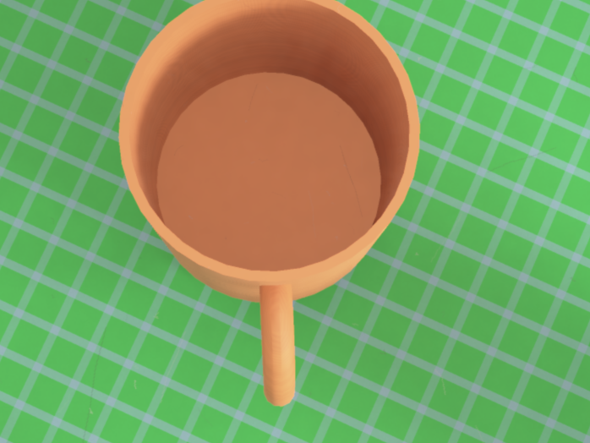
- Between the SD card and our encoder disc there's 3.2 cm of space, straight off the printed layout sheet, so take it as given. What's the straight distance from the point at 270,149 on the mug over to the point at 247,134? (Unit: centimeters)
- 1cm
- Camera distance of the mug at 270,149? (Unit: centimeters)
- 50.4cm
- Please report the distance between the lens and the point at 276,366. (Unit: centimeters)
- 41.1cm
